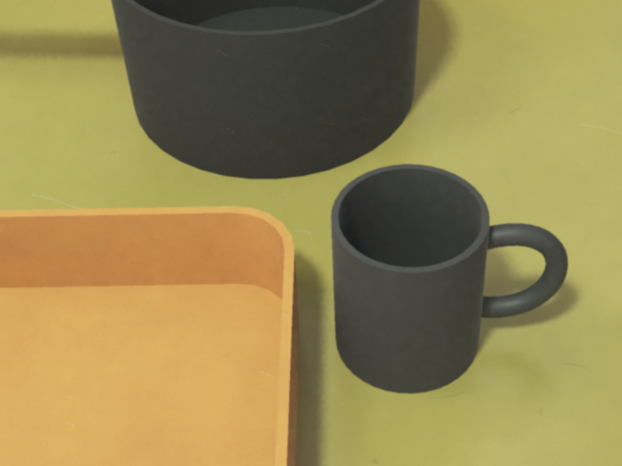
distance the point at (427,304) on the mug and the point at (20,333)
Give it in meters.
0.2 m.
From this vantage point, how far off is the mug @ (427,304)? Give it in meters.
0.48 m.
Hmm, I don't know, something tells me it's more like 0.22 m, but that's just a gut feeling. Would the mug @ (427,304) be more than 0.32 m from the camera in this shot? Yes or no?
Yes.
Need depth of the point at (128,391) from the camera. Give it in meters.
0.52 m.
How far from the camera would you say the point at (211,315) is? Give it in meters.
0.55 m.
